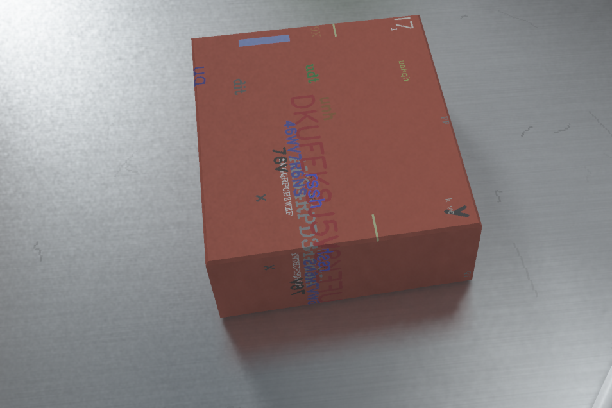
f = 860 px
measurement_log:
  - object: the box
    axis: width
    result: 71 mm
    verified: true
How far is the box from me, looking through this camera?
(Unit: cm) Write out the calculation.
Real span = 7.1 cm (as stated)
Opposite edges: (200, 179), (456, 140)
Span in the image = sqrt((456 - 200)^2 + (179 - 140)^2) = 259 px
Distance from the camera = focal length * real span / span in the image = 860 * 7.1 / 259 = 23.6 cm
